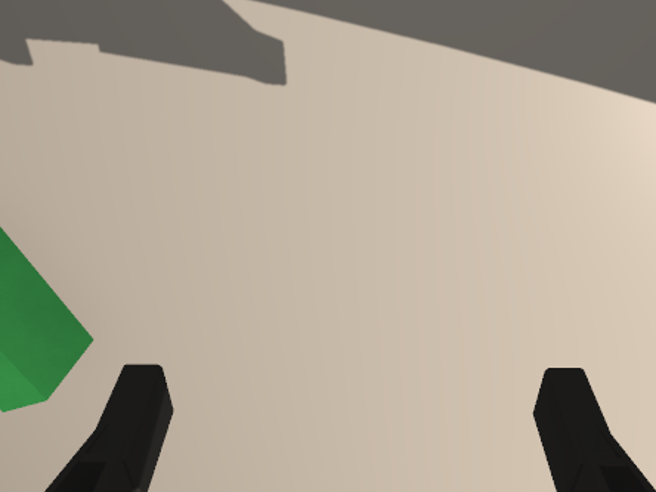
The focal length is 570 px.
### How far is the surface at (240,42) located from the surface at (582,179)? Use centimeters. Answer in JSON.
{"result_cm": 15.9}

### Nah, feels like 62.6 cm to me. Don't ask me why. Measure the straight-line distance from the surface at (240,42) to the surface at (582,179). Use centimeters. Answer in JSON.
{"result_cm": 15.9}

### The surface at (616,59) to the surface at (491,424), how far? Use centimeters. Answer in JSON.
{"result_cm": 21.4}

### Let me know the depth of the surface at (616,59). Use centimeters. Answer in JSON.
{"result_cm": 21.7}

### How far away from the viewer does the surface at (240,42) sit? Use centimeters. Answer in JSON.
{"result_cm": 24.1}

